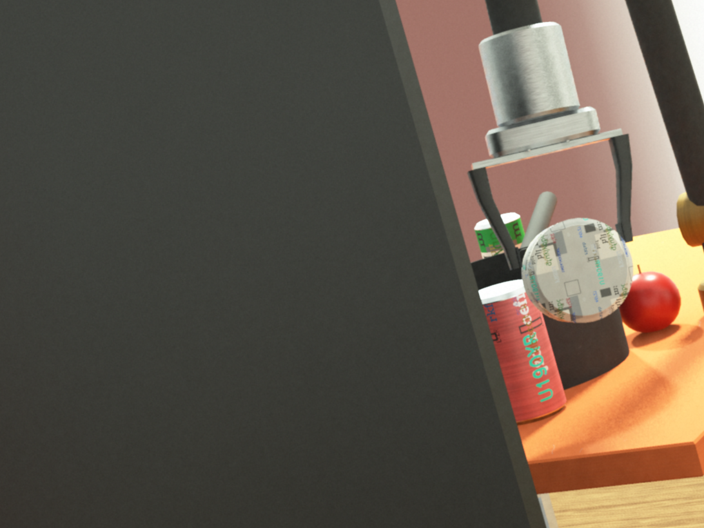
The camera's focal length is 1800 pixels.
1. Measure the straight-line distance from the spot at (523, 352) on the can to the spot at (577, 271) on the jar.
152 mm
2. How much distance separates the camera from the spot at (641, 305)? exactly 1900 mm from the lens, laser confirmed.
1900 mm
